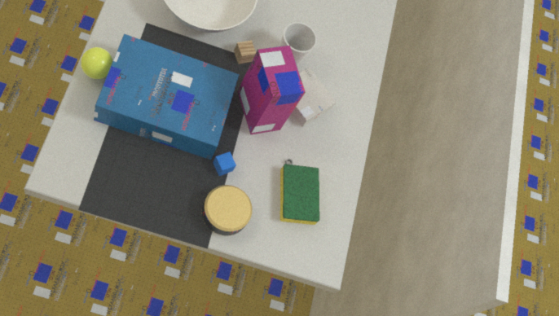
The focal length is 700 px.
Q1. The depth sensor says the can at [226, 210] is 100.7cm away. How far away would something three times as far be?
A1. 302.1cm.

